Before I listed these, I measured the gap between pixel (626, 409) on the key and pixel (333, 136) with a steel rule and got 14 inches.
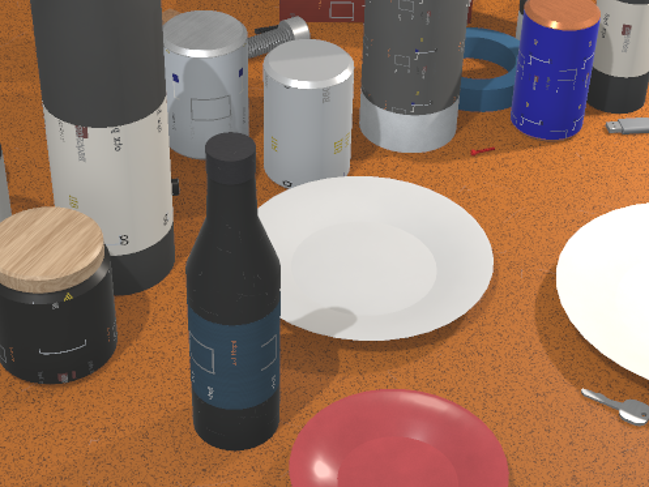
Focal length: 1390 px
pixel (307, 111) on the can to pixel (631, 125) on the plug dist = 13.5 inches.
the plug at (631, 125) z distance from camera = 52.7 inches.
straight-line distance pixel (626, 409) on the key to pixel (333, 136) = 14 inches.
